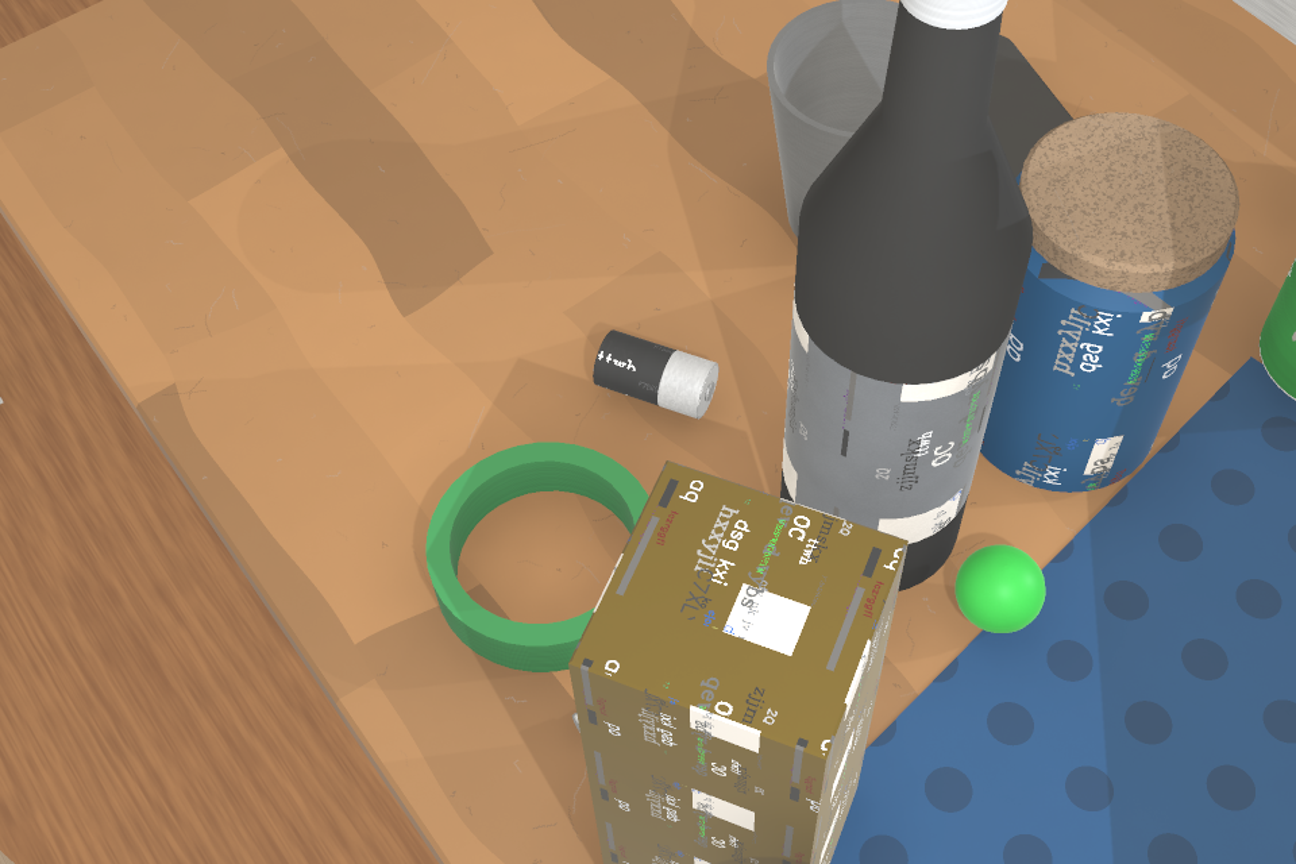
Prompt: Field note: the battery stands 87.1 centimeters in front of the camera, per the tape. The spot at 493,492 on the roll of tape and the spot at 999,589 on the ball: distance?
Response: ~26.9 centimeters

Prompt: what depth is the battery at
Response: 87.1 centimeters

